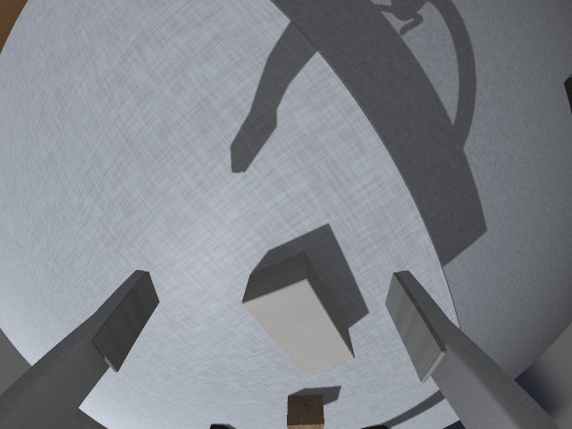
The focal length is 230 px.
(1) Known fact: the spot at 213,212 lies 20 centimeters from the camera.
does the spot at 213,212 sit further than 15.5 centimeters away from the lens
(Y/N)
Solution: Y.
